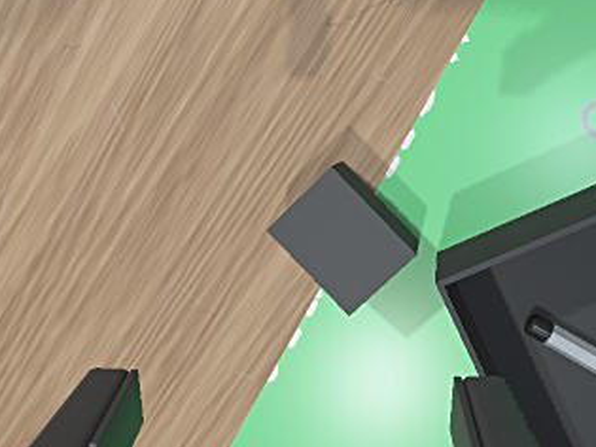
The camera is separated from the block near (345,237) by 24.8cm.
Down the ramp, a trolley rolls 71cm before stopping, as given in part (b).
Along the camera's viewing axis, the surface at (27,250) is 31cm out.
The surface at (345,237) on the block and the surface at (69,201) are 13.1cm apart.
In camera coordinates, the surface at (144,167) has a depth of 29.2cm.
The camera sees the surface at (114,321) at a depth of 30.7cm.
